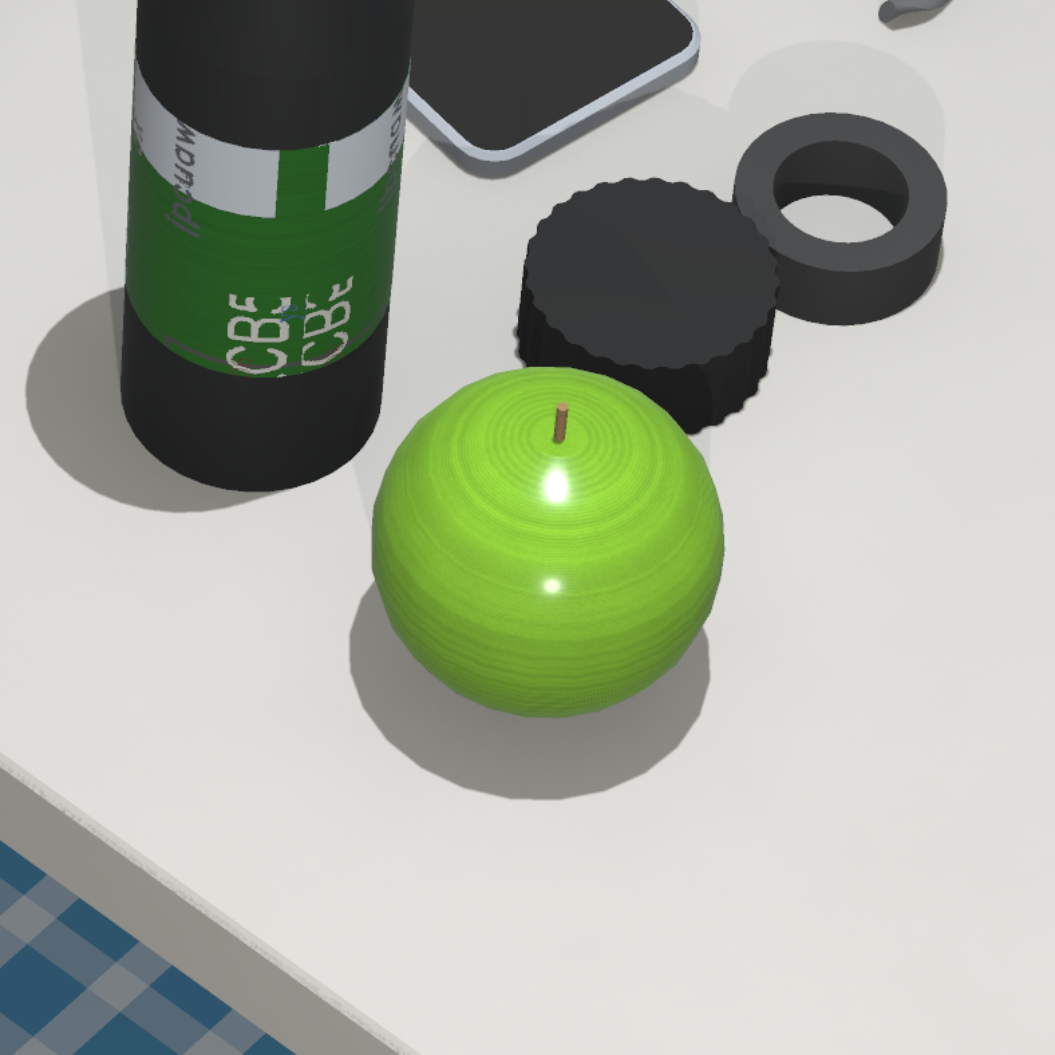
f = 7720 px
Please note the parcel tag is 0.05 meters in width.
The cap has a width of 0.06 meters.
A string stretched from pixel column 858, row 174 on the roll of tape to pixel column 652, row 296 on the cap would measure 0.08 meters.
